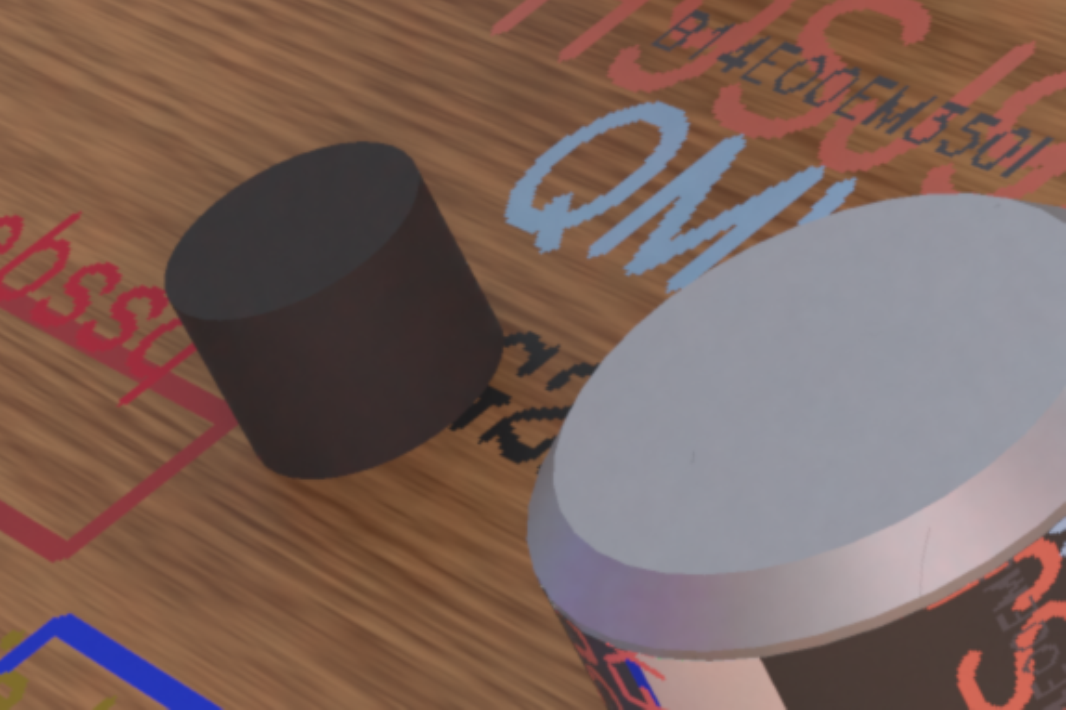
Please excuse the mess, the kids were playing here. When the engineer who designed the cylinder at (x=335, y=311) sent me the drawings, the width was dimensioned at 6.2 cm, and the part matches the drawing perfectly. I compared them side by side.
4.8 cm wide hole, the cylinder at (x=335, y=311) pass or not No.
